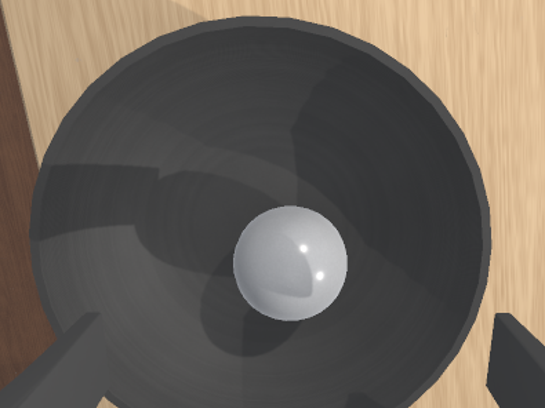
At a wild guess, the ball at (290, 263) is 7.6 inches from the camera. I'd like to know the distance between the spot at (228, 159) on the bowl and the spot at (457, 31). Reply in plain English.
Measured point to point, the spot at (228, 159) on the bowl and the spot at (457, 31) are 4.1 inches apart.
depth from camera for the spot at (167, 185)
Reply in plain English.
The depth at the spot at (167, 185) is 7.3 inches.
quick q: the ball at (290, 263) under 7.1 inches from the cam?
yes
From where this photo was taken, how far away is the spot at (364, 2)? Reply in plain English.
Relative to the camera, the spot at (364, 2) sits at a depth of 6.8 inches.
